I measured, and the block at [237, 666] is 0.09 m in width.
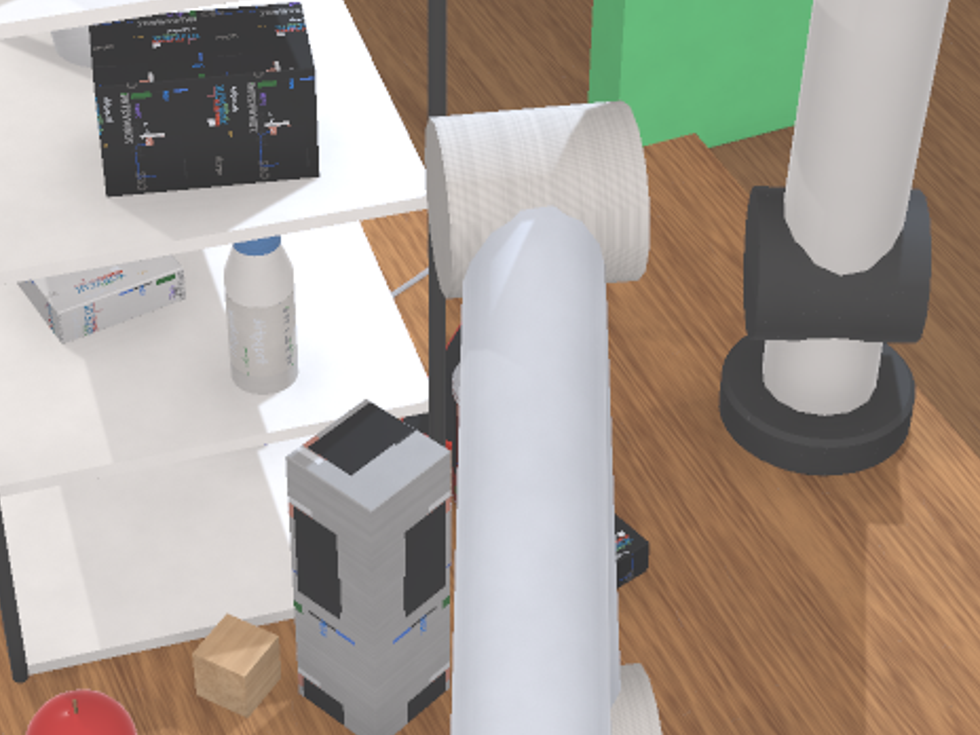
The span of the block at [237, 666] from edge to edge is 0.09 m.
